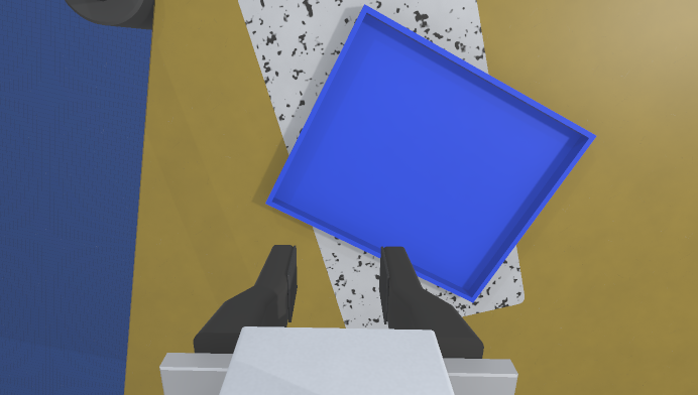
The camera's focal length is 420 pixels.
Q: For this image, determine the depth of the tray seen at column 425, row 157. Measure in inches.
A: 18.5 inches.
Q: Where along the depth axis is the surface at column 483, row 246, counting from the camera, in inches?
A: 20.1 inches.
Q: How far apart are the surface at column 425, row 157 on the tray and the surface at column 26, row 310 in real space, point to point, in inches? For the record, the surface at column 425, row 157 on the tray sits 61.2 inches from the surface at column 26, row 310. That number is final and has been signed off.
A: 61.2 inches.
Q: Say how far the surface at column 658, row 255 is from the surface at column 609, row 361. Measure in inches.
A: 6.7 inches.
